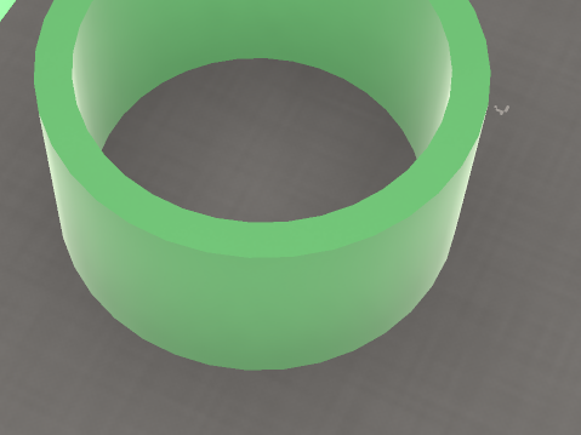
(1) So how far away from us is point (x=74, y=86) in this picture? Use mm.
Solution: 289 mm
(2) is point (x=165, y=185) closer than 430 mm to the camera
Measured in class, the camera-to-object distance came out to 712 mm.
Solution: nope
